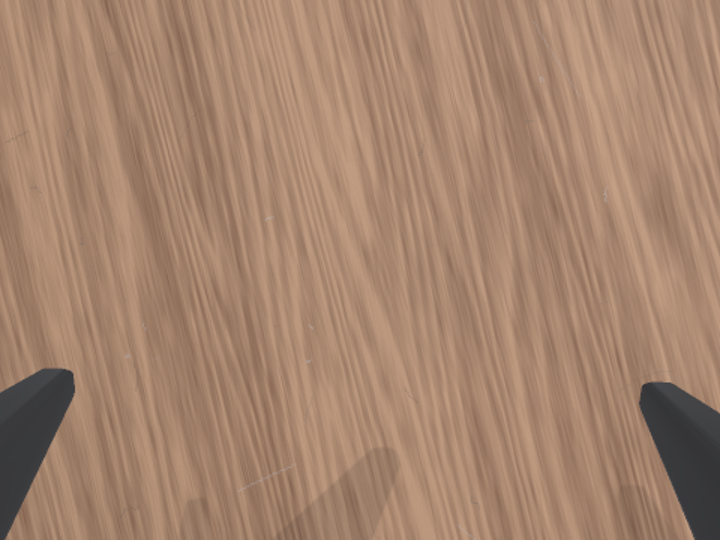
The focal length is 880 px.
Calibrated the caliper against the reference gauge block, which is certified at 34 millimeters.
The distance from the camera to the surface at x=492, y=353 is 206 millimeters.
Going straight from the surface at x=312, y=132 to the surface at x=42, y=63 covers 73 millimeters.
